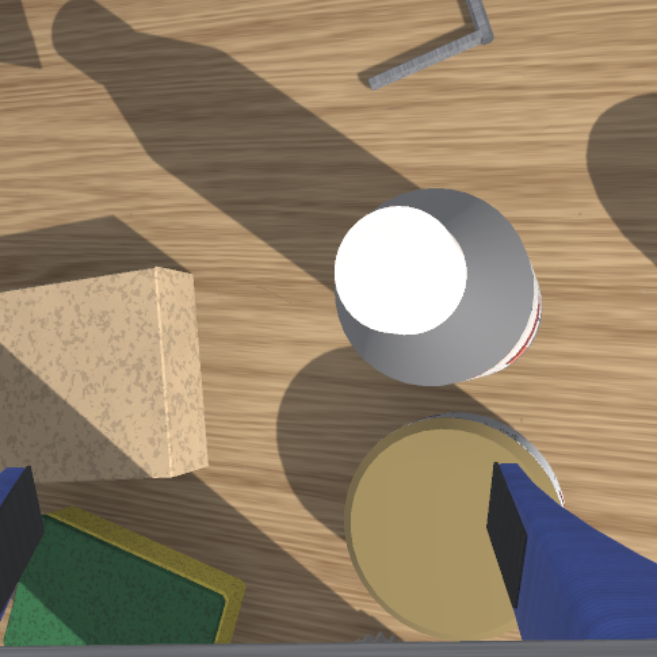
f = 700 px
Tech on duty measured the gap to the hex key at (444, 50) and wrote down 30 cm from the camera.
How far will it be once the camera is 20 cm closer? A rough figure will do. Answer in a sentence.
That comes to 10 cm.
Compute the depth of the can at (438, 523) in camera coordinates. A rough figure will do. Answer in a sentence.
The range from the camera to the can at (438, 523) is 26 cm.
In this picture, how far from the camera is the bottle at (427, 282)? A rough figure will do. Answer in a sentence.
The z-distance from the camera to the bottle at (427, 282) is 16 cm.
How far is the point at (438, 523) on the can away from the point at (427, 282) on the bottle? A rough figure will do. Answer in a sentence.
Going straight from the point at (438, 523) on the can to the point at (427, 282) on the bottle covers 13 cm.
